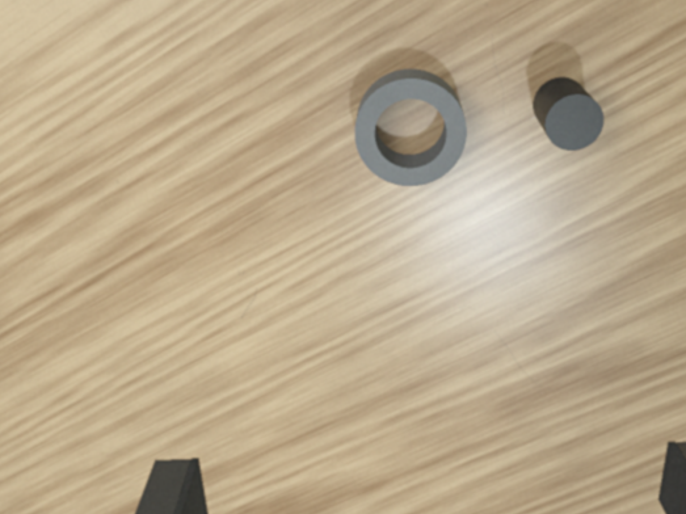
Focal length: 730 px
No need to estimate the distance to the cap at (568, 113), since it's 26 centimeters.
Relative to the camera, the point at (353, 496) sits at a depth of 39 centimeters.
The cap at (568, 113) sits 26 centimeters from the camera.
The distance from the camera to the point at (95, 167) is 31 centimeters.
